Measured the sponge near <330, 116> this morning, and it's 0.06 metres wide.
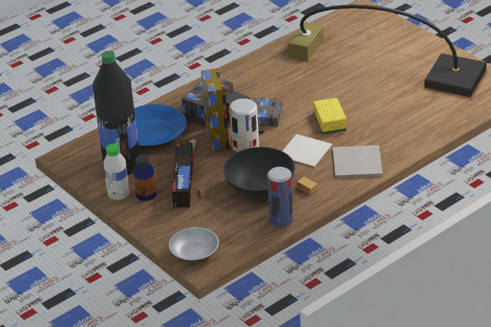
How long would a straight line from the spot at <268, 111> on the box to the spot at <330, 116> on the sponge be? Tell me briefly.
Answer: 0.14 metres
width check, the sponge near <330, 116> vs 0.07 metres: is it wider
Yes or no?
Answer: No.
